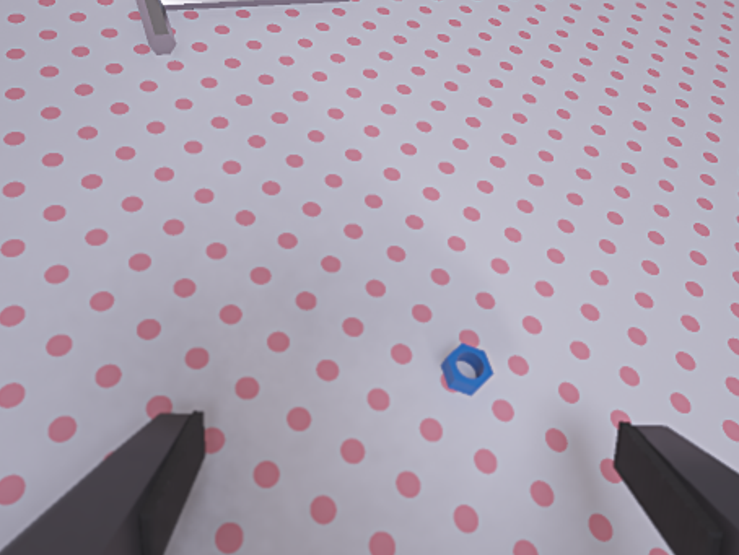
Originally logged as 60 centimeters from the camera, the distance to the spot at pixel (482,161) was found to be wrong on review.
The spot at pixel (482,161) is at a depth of 17.9 centimeters.
